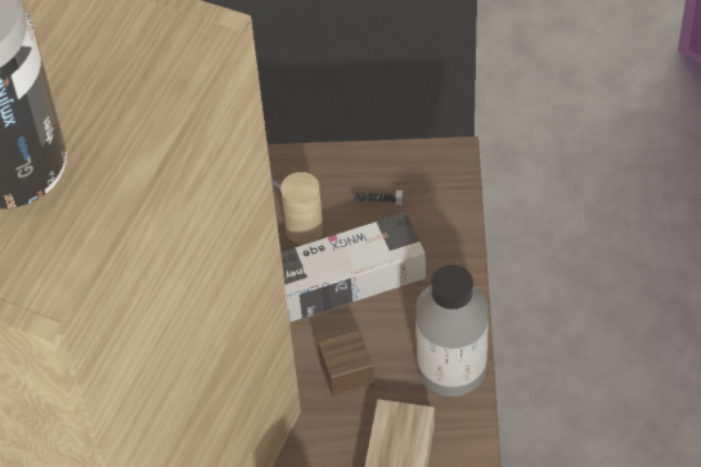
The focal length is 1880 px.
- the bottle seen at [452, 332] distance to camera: 4 feet
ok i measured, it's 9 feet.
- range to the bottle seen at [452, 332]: 9 feet
